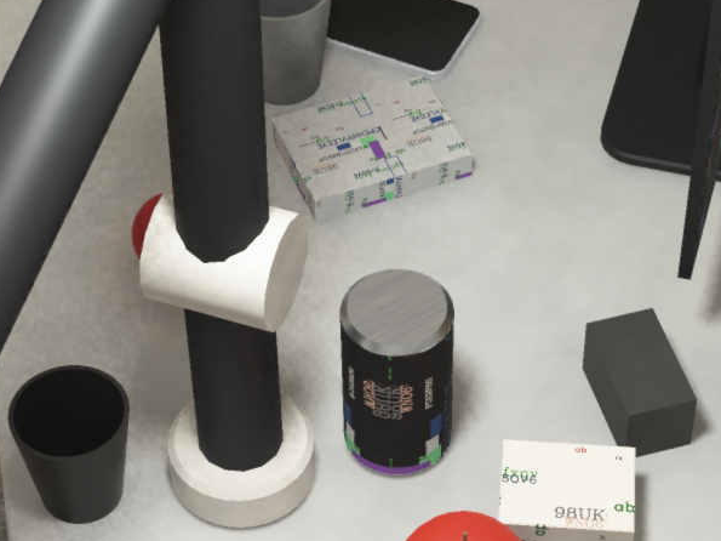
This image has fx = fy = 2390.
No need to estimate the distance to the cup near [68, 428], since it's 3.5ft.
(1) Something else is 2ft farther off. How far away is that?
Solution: Going by the figure you gave, it's 5.5ft.
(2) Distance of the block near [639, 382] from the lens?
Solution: The depth is 3.5ft.
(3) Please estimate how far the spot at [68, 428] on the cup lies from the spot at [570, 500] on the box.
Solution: It comes to 0.7ft.
